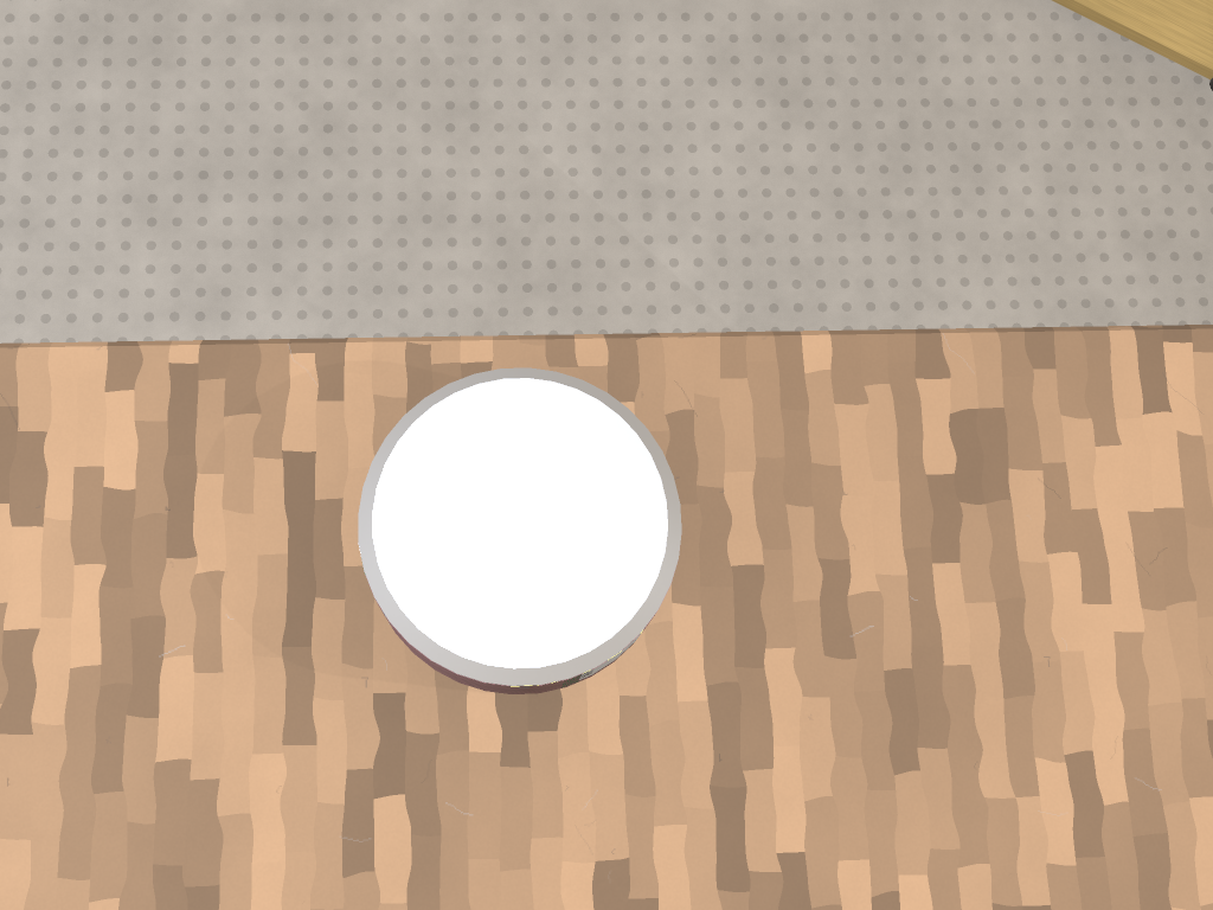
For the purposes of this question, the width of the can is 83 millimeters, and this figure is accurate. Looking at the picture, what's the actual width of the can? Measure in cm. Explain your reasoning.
Real span: about 8.3 cm (given)
No estimate is needed, so the answer is 8.3 cm.
